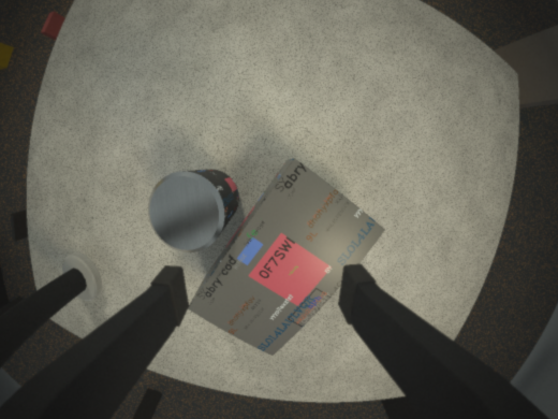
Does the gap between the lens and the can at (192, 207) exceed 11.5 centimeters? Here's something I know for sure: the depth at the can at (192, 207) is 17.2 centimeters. yes
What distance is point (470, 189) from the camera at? about 28.2 centimeters
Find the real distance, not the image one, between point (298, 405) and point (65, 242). about 169.3 centimeters
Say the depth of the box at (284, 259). about 20.1 centimeters
